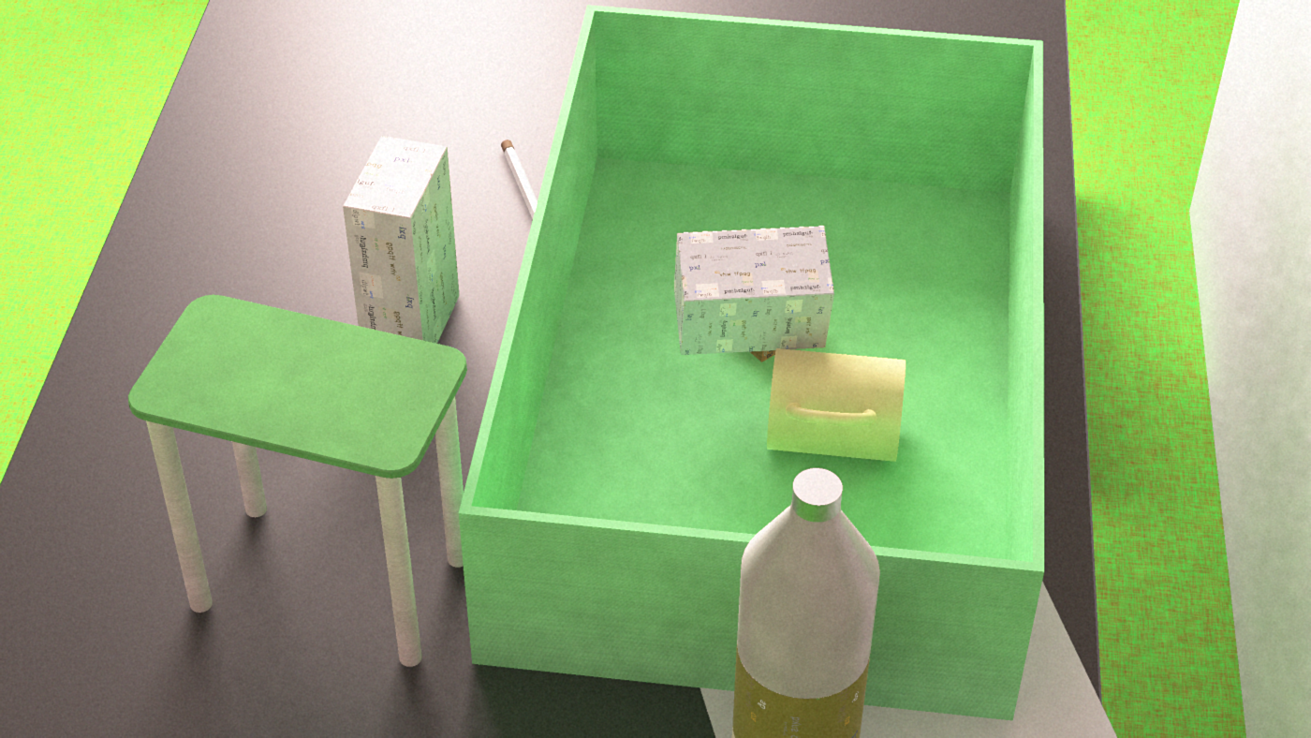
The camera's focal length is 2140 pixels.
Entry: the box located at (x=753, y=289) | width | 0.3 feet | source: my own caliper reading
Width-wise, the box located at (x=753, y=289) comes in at 0.3 feet.
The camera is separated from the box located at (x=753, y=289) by 4 feet.
